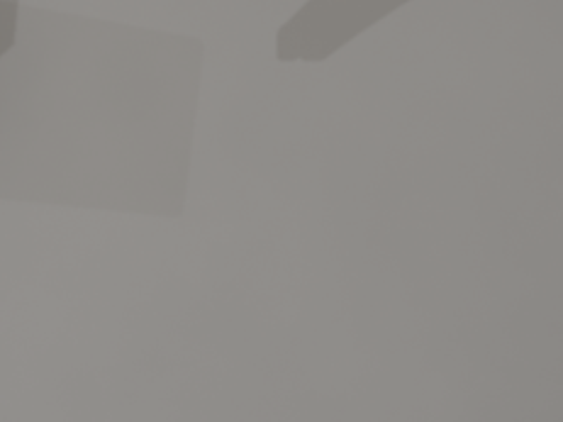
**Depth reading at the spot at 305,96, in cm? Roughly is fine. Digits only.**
24

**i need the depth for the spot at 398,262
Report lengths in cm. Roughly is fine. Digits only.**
25

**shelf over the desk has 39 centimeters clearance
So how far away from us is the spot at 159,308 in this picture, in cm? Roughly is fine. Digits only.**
24

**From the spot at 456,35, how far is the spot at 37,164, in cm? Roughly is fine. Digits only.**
11

